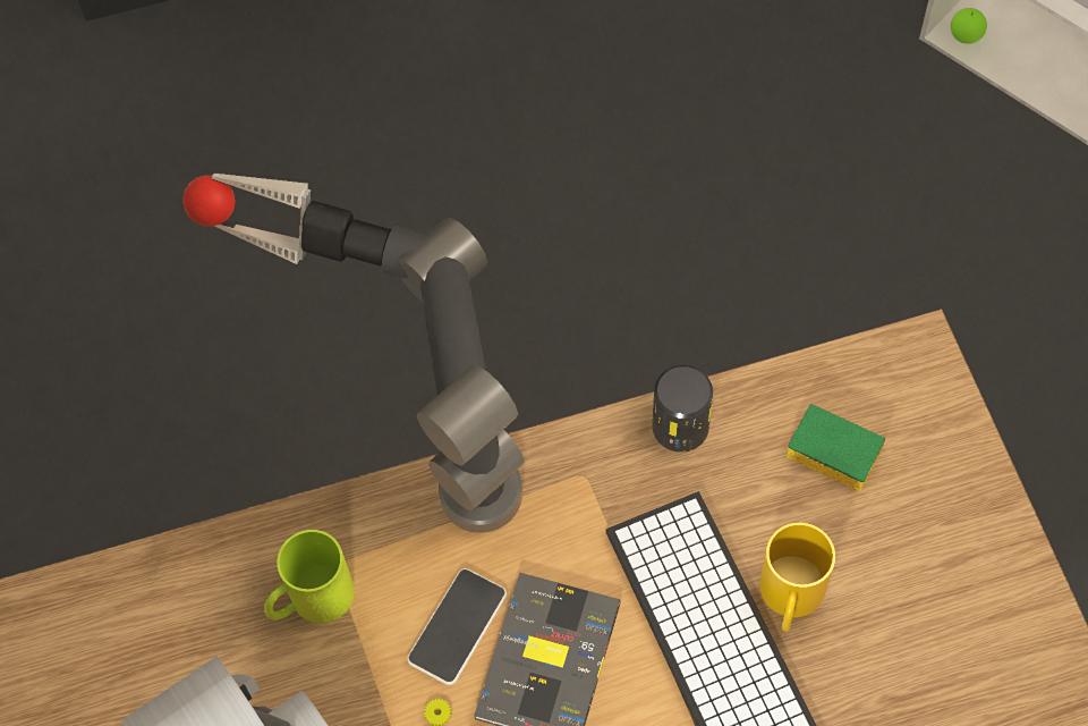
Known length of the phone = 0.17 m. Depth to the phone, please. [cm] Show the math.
True size ≈ 17.0 cm (your figure)
Edges: (428, 674), (486, 578)
Size in pixels = √((486 - 428)² + (674 - 578)²) = 112 px
Focal length ≈ 1830 px
Depth = focal length × true size / size in pixels = 1830 × 17.0 / 112 = 277.8 cm
